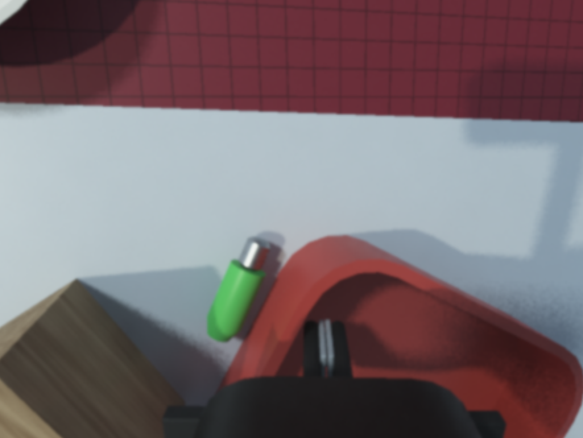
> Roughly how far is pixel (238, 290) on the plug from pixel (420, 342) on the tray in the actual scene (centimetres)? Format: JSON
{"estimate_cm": 10.8}
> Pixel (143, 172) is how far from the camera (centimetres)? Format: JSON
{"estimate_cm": 17.4}
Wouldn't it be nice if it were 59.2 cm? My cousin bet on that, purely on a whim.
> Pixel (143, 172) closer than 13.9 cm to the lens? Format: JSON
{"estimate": false}
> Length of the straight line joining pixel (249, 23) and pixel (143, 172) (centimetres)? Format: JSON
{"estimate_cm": 7.8}
